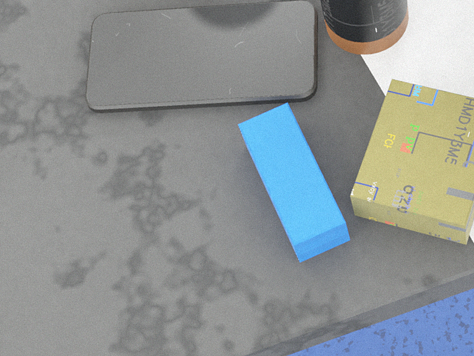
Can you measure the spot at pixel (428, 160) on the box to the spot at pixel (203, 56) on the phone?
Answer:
16.9cm
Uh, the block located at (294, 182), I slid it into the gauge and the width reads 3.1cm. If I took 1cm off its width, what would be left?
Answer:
2.1cm
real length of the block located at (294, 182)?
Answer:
8.6cm
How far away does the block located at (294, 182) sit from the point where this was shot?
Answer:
70.1cm
